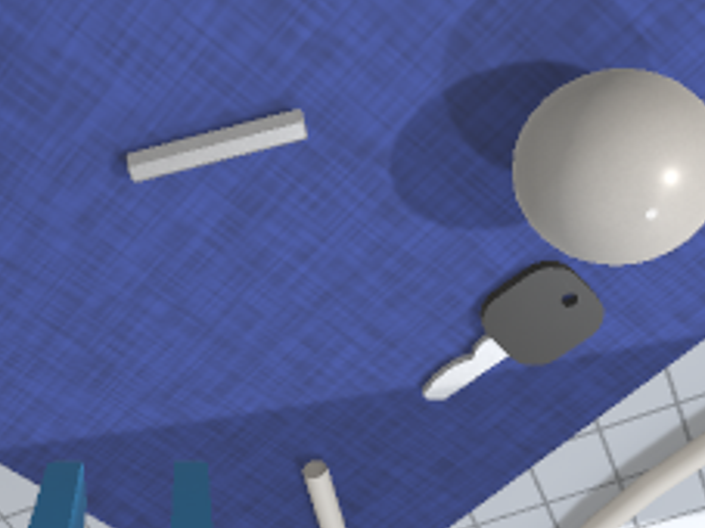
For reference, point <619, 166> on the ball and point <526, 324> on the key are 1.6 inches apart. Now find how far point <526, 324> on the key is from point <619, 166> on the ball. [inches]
1.6 inches
